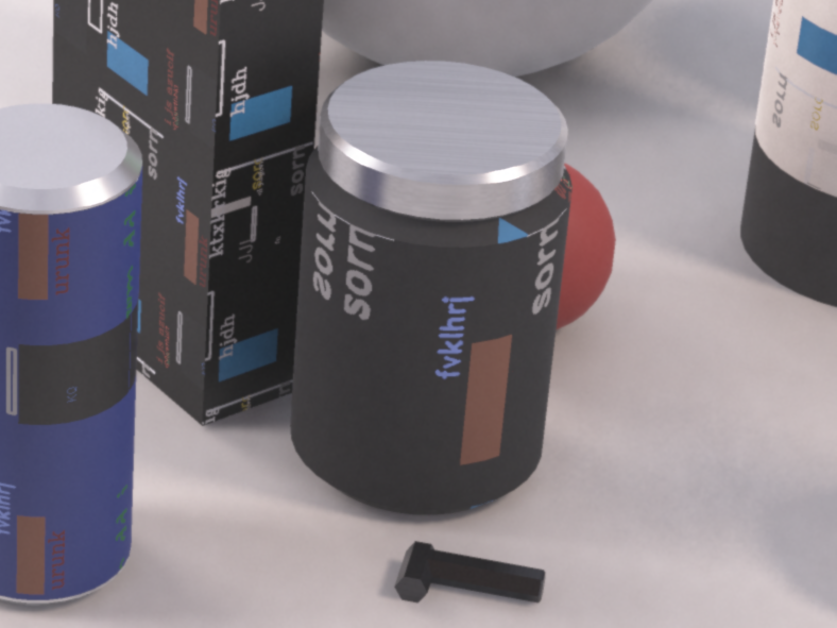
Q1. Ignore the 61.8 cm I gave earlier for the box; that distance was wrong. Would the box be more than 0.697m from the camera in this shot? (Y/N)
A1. Y

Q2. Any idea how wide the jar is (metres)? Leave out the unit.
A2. 0.074

